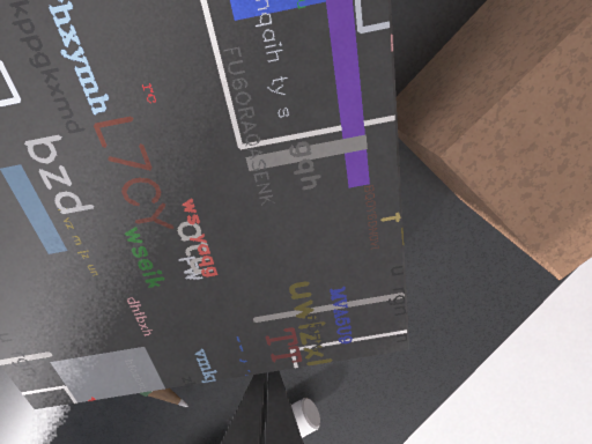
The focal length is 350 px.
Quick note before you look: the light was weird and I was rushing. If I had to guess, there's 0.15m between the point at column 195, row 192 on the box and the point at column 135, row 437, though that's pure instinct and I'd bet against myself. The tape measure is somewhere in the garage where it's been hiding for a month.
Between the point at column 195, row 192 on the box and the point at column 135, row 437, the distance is 0.182m.
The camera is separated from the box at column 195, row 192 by 0.089m.
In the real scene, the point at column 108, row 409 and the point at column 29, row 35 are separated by 0.186m, point to point.
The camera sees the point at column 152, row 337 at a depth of 0.109m.
